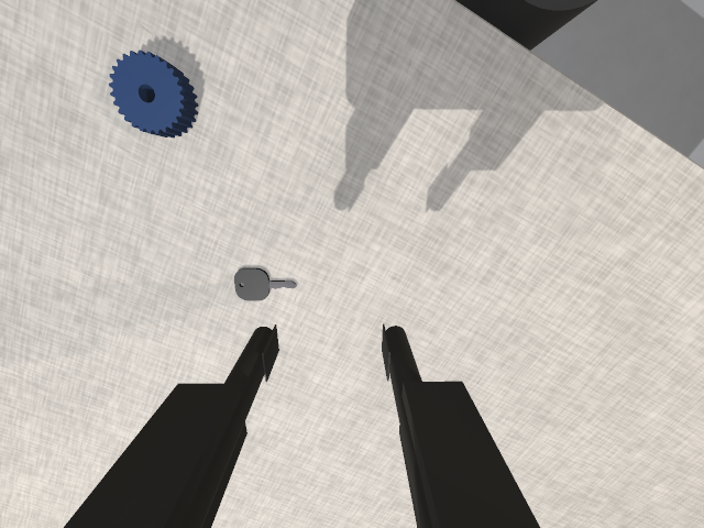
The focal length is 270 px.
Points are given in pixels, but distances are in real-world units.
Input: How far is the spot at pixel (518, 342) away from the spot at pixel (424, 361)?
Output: 83 millimetres.
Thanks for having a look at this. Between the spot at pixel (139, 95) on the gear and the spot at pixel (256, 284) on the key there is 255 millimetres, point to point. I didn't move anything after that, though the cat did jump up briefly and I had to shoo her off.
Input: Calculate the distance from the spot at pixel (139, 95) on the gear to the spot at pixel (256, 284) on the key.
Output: 255 millimetres.
